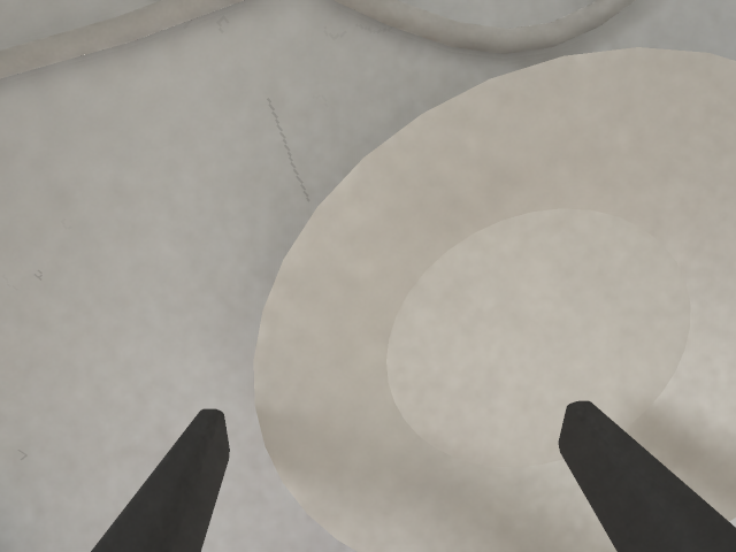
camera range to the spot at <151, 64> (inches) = 3
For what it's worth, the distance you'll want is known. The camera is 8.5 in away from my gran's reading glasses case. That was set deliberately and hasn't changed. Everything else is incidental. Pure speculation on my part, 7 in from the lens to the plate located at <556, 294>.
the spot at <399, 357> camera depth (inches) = 4
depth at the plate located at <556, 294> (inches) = 4
